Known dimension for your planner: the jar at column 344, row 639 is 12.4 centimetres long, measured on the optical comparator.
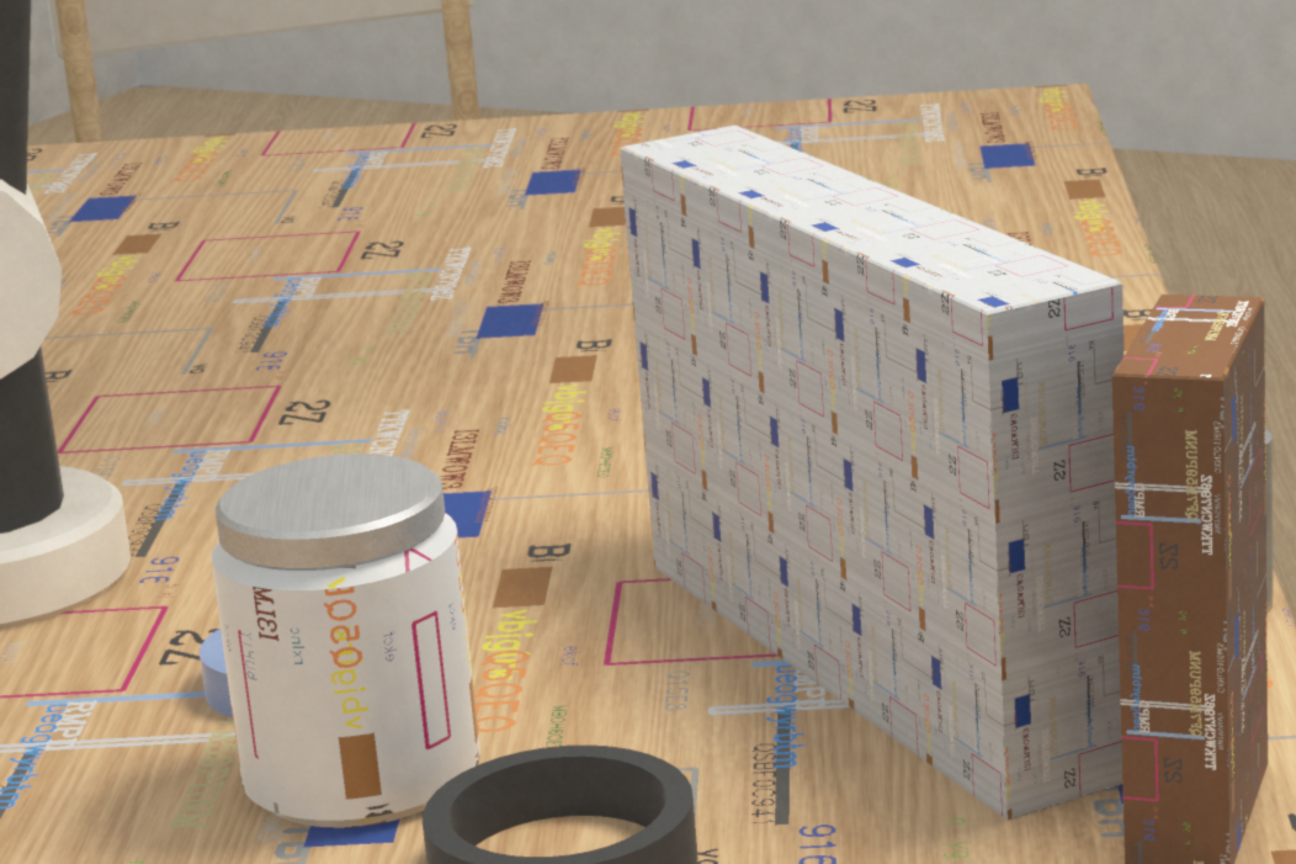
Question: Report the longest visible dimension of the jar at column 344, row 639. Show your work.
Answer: Actual span = 12.4 cm (given)
Answer: 12.4 cm
